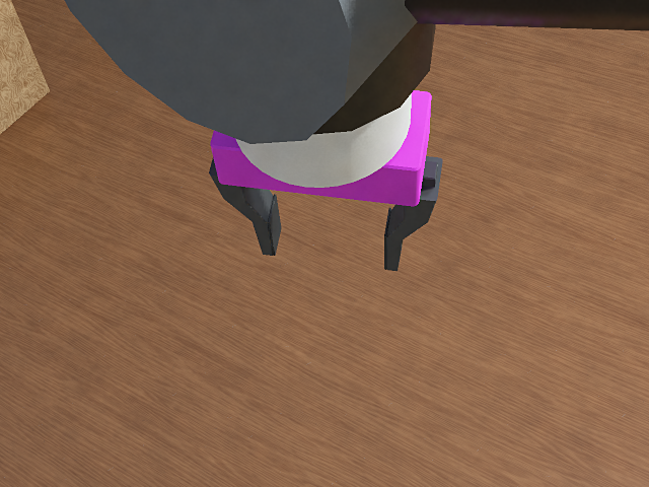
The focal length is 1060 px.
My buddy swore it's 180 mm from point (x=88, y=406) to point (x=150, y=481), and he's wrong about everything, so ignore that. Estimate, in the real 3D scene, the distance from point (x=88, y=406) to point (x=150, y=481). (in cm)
~20.1 cm
